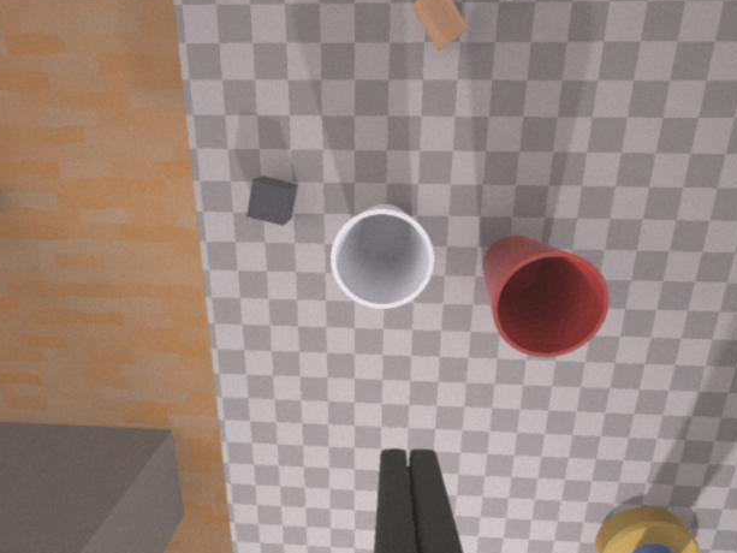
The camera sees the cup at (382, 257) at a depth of 37.3 cm.
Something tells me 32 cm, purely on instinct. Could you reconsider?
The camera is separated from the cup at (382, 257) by 37.3 cm.
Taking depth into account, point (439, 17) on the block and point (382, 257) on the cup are 18 cm apart.
